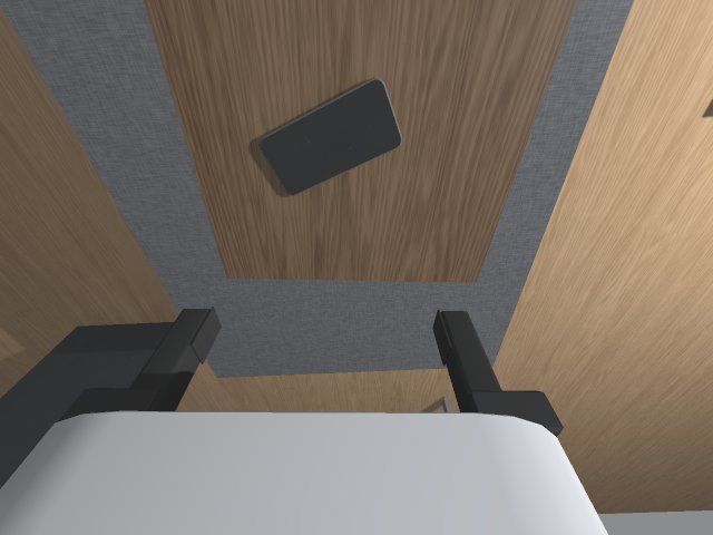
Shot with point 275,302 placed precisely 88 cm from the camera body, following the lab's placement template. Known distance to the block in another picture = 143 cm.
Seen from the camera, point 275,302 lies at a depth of 88 cm.
